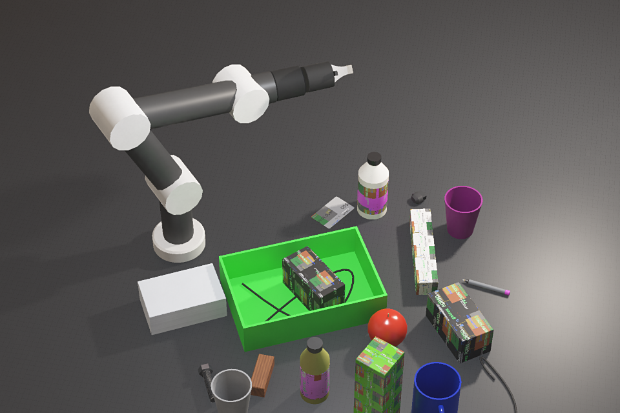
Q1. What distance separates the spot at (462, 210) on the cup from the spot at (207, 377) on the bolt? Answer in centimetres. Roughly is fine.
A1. It comes to 69 cm.

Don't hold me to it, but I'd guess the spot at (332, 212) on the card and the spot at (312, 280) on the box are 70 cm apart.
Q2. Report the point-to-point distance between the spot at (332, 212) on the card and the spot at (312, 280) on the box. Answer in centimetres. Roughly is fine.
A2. That's roughly 29 cm.

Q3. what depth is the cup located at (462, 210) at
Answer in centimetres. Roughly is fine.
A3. Looks like 306 cm.

